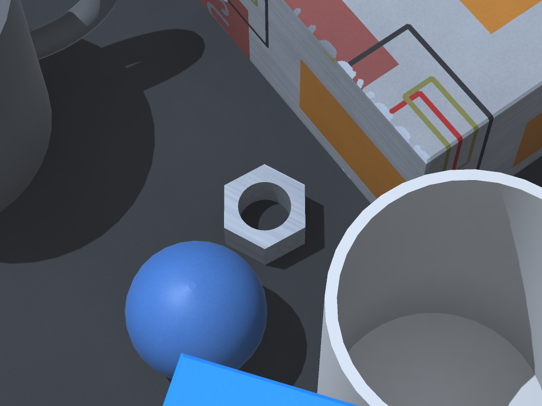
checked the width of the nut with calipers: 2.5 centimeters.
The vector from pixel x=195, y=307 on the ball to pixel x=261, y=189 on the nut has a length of 6.4 centimeters.
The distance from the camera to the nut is 46.7 centimeters.
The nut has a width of 2.5 centimeters.
